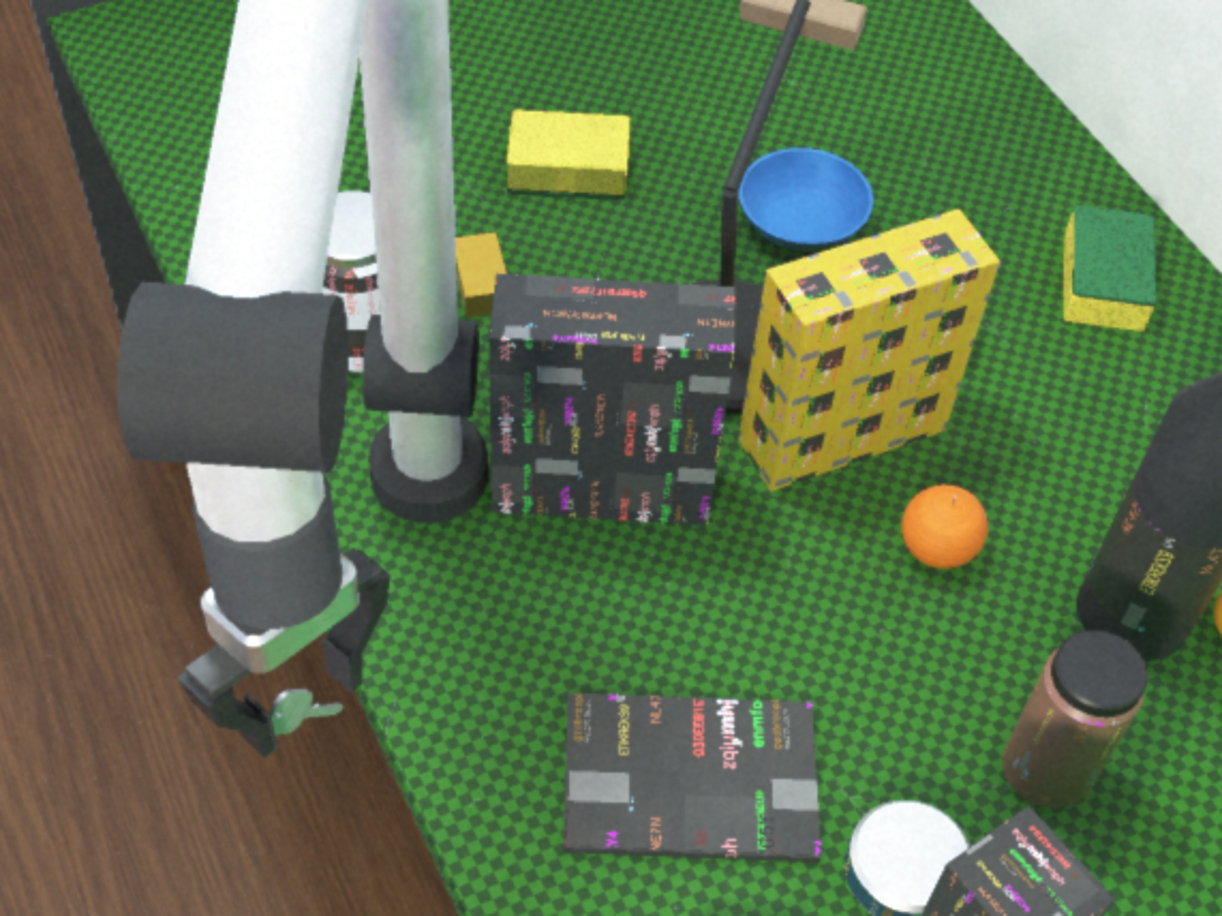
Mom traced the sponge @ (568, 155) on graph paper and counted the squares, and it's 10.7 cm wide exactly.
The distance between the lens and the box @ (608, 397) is 128.9 cm.
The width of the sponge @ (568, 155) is 10.7 cm.
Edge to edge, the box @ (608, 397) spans 17.1 cm.
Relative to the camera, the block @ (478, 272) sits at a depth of 153.3 cm.
